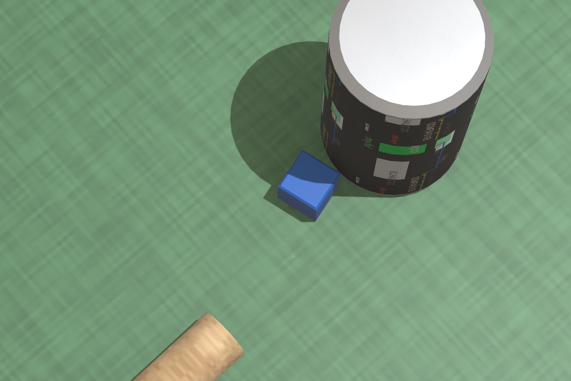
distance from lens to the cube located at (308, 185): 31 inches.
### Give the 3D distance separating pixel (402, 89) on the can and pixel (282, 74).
Approximately 6 inches.

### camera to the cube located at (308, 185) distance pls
31 inches.

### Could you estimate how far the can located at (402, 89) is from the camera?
Approximately 27 inches.

